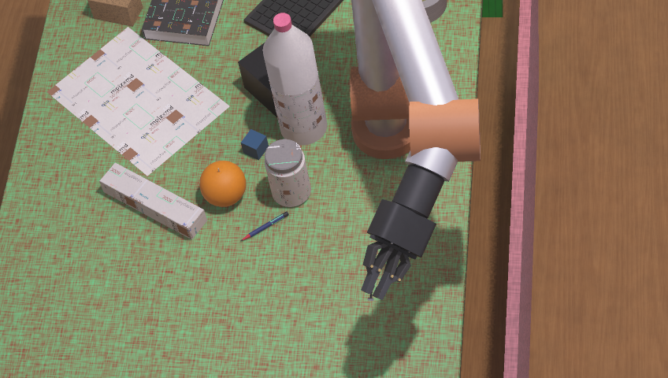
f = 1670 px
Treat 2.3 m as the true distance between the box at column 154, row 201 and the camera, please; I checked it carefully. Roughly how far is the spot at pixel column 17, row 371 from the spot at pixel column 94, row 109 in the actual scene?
0.43 m
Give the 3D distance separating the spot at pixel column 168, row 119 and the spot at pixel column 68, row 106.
0.16 m
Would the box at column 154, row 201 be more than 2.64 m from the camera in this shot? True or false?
false
